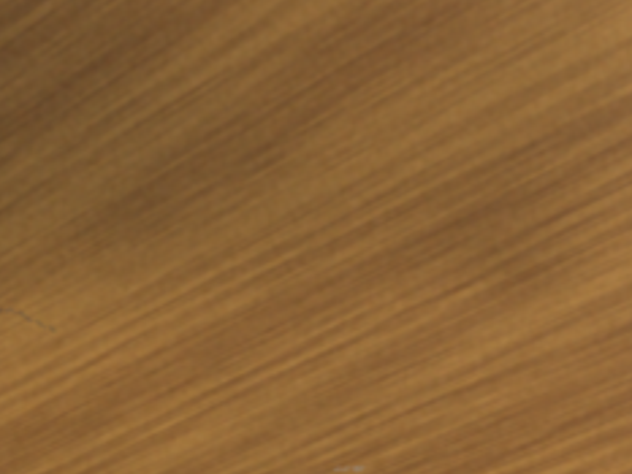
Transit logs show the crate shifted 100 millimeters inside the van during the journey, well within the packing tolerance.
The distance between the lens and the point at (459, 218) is 138 millimeters.
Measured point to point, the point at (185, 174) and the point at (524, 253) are 44 millimeters apart.
